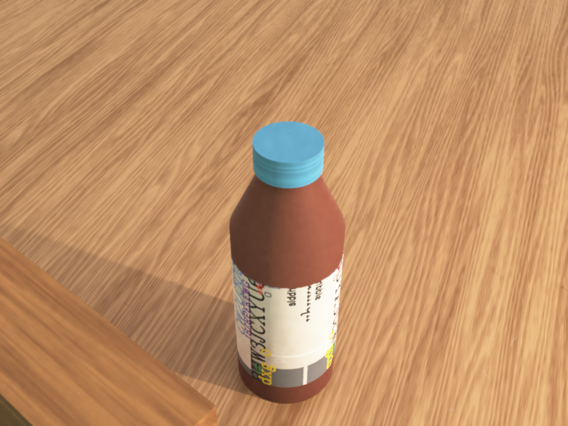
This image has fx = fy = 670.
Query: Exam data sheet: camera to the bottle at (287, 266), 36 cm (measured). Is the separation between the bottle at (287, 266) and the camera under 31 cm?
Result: No.
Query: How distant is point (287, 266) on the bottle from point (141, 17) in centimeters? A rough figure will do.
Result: 63 cm.
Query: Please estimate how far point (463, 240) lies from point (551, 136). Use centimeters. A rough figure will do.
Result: 20 cm.
